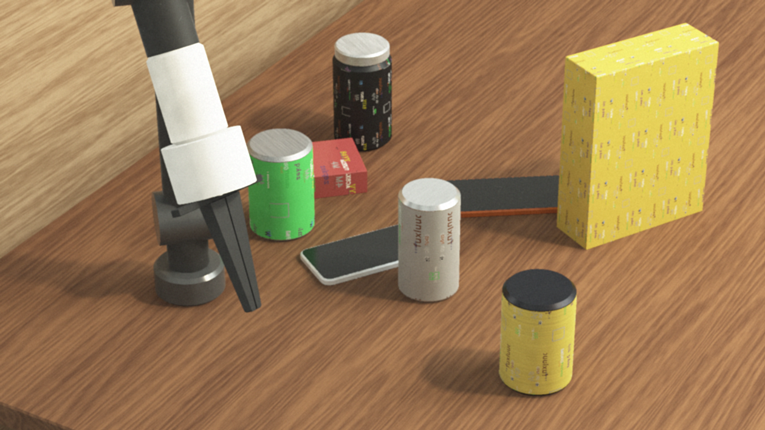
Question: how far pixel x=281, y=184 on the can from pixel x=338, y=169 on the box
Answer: 0.14 meters

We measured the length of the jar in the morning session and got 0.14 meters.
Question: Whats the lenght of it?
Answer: 0.14 meters

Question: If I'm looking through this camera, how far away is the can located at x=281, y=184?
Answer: 2.08 meters

